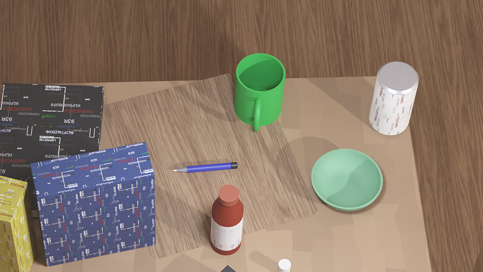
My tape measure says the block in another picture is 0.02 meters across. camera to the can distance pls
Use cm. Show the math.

True size: about 6.4 cm
Endpoints: (373, 94), (413, 102)
Apparent size = sqrt((413 - 373)^2 + (102 - 94)^2) = 41 px
Focal length: about 1410 px
Depth = focal length * true size / apparent size = 1410 * 6.4 / 41 = 220.1 cm
